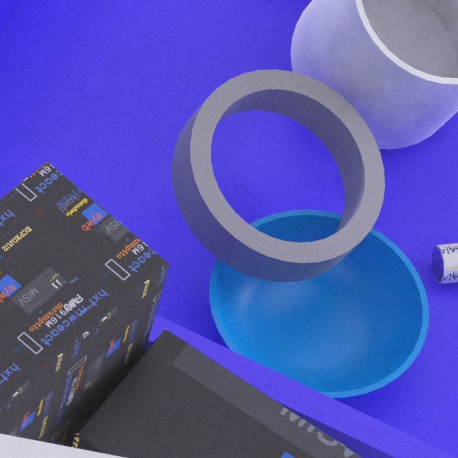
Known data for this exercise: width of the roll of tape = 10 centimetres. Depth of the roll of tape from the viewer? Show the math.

Actual size = 10.0 cm (from the question)
Opposite edges: (201, 105), (354, 247)
Size in pixels = sqrt((354 - 201)**2 + (247 - 105)**2) = 209 px
Focal length ~ 3610 px
Distance = focal length * actual size / size in pixels = 3610 * 10.0 / 209 = 172.7 cm
